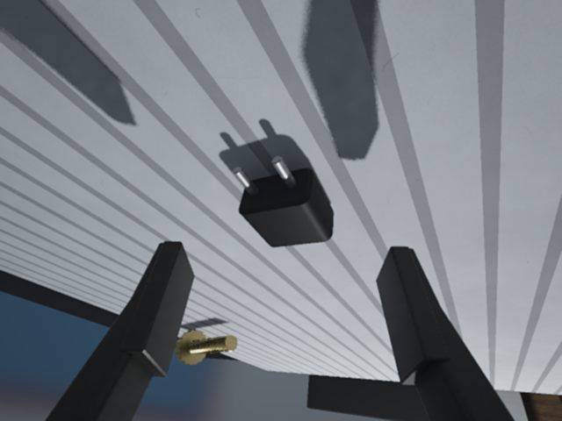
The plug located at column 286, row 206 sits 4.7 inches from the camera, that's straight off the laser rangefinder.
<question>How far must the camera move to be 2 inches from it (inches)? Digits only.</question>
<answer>2.7</answer>
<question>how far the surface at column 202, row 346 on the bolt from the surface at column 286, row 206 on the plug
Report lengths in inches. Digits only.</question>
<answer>13.9</answer>
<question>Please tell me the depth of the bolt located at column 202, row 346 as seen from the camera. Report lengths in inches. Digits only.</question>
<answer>15.6</answer>
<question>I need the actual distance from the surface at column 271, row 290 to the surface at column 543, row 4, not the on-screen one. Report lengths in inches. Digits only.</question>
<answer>9.4</answer>
